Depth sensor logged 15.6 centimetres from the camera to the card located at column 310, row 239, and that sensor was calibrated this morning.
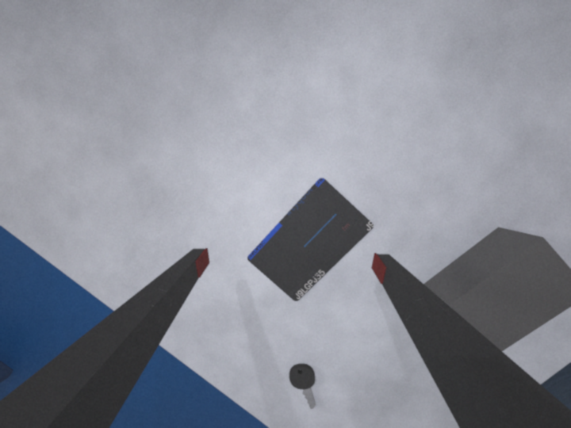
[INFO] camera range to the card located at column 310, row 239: 15.6 centimetres
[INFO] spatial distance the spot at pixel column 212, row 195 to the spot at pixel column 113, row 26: 13.5 centimetres
